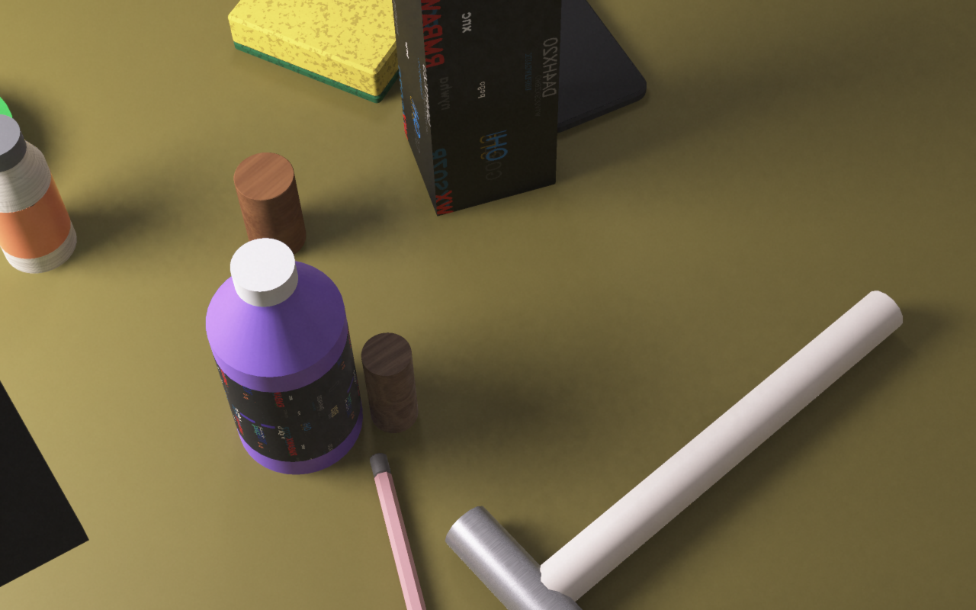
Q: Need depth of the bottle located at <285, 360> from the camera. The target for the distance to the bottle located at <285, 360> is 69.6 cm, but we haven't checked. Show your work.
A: Physical size ≈ 6.6 cm
Opposite edges: (220, 375), (349, 335)
Apparent size = √((349 − 220)² + (375 − 335)²) = 135 px
Focal length ≈ 1540 px
Distance from the camera = focal length × physical size / apparent size = 1540 × 6.6 / 135 = 75.3 cm
